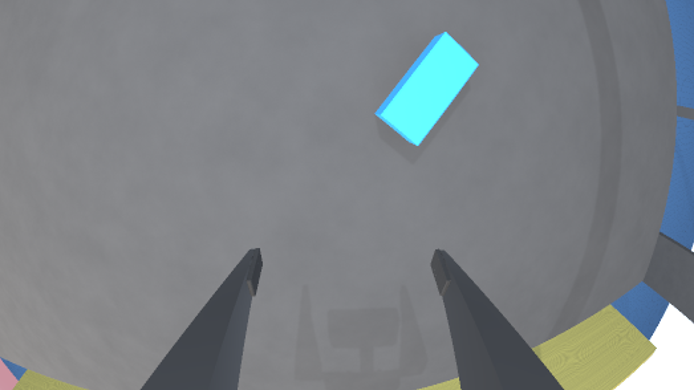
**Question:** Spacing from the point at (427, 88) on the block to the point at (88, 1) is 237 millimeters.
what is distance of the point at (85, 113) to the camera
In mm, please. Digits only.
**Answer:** 135

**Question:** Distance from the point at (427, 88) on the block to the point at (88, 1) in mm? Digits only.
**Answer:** 237

